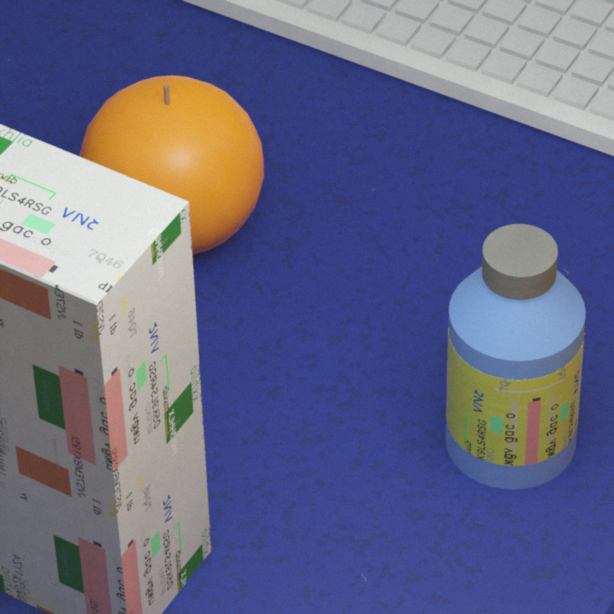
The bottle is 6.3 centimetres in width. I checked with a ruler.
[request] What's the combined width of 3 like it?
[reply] 18.9 centimetres
